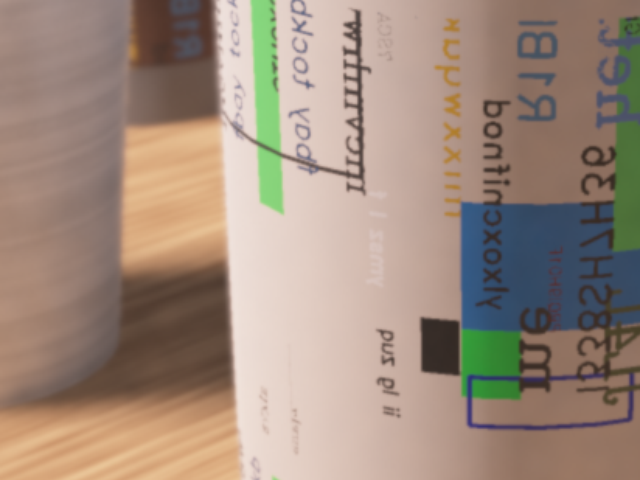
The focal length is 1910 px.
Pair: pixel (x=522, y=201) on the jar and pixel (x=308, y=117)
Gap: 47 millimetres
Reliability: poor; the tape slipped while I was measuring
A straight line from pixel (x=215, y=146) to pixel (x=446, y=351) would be 255 millimetres long.
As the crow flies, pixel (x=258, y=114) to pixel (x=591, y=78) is 38 millimetres.
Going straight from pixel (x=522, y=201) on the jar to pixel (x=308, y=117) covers 24 millimetres.
